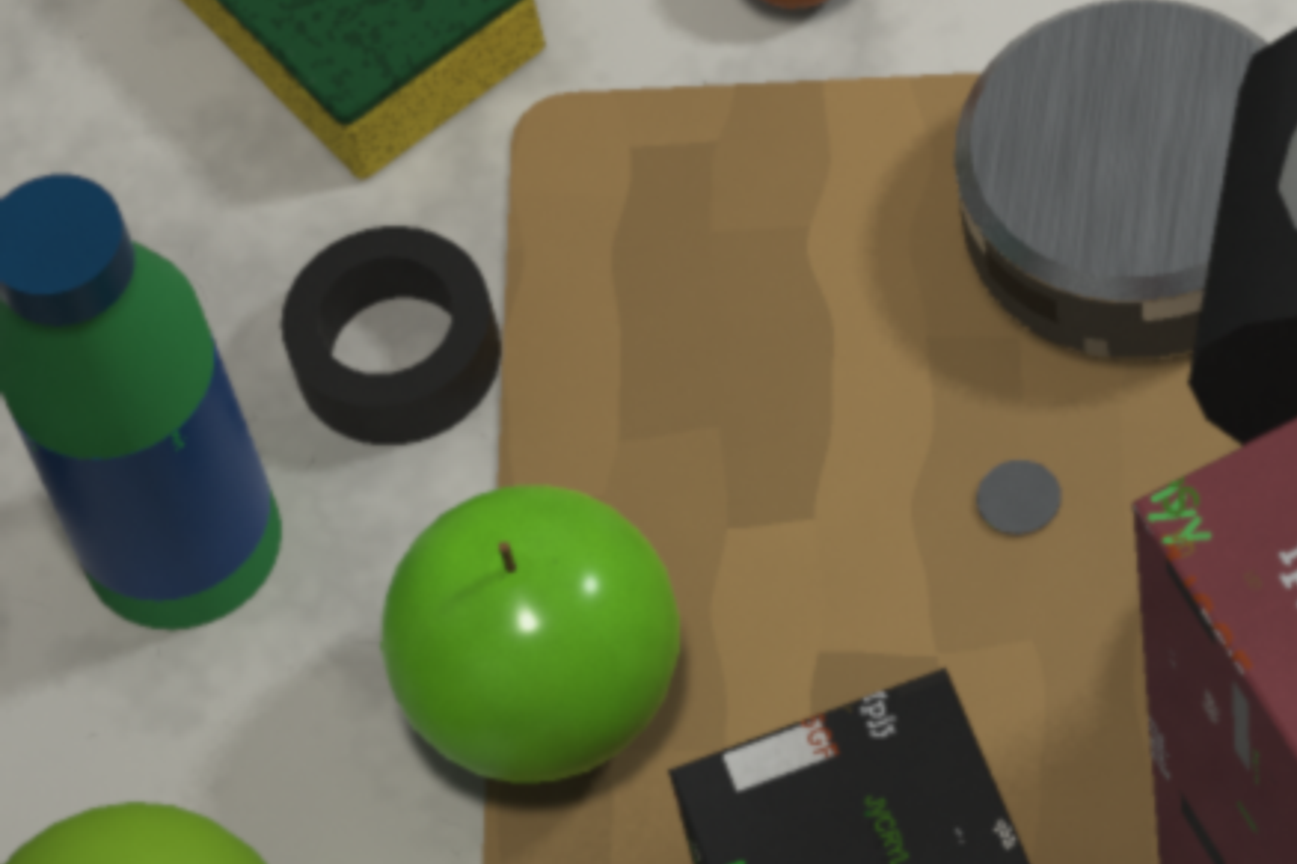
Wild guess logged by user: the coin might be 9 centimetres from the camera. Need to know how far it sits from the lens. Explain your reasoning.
Real span ≈ 1.9 cm
Endpoints: (977, 498), (1061, 498)
Span in the image = 1061 - 977 = 84 px
Focal length ≈ 4920 px
Depth = focal length * real span / span in the image = 4920 * 1.9 / 84 = 111.3 cm
